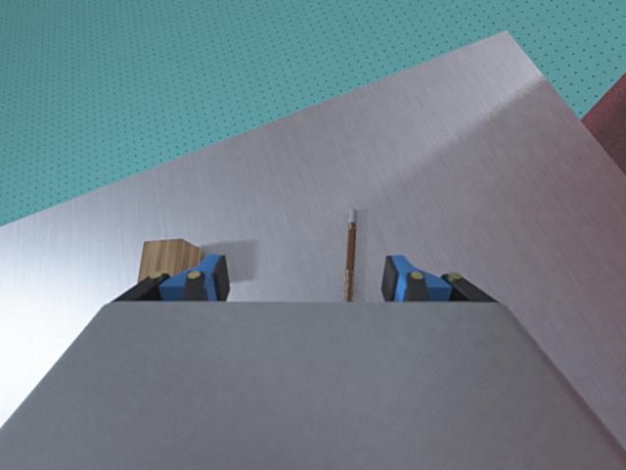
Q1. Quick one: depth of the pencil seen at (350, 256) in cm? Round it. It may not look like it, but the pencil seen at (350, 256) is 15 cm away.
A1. 15 cm.

